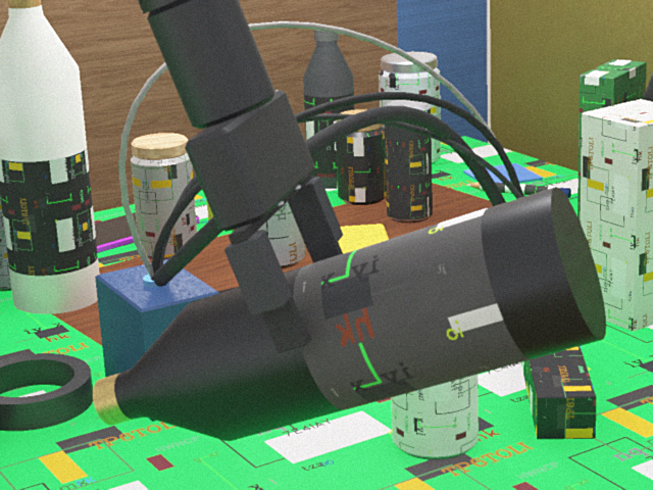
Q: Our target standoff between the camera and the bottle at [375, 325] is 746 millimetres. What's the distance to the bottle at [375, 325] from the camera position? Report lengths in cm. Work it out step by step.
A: Physical size ≈ 8.5 cm
Opposite edges: (322, 261), (365, 403)
Apparent size = sqrt((365 - 322)^2 + (403 - 261)^2) = 148 px
Focal length ≈ 1400 px
Depth = focal length * physical size / apparent size = 1400 * 8.5 / 148 = 80.4 cm
